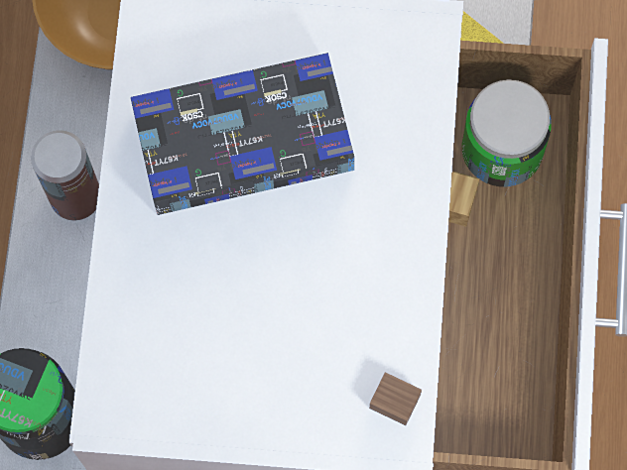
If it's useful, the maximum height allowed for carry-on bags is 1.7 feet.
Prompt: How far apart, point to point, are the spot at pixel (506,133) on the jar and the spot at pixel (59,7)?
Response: ~1.8 feet

